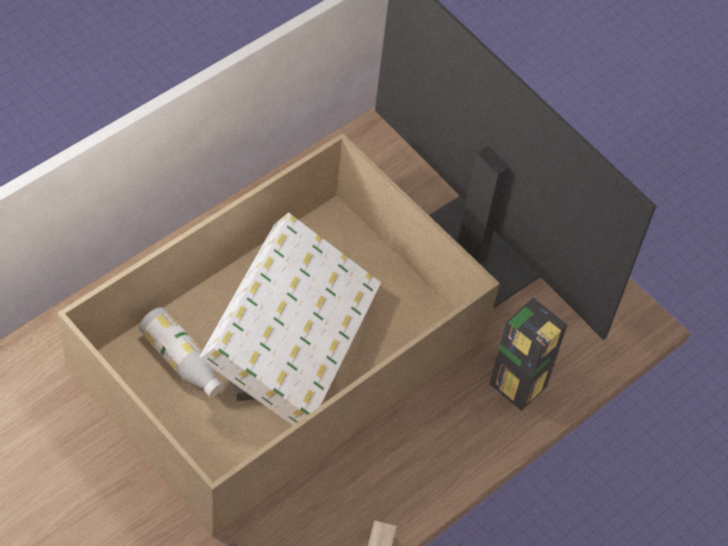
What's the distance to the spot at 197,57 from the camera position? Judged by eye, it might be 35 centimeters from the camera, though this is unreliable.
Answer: 421 centimeters.
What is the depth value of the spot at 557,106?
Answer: 421 centimeters.
